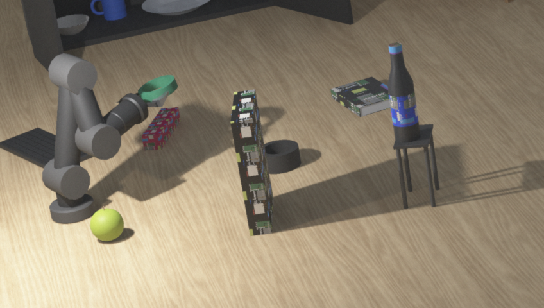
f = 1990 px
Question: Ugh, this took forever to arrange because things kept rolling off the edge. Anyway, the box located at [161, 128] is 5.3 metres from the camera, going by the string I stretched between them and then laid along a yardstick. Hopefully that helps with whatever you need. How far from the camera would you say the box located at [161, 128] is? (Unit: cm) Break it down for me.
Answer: Distance from the camera ≈ 530.0 cm (your figure)
No estimate is needed, so the answer is 530.0 cm.
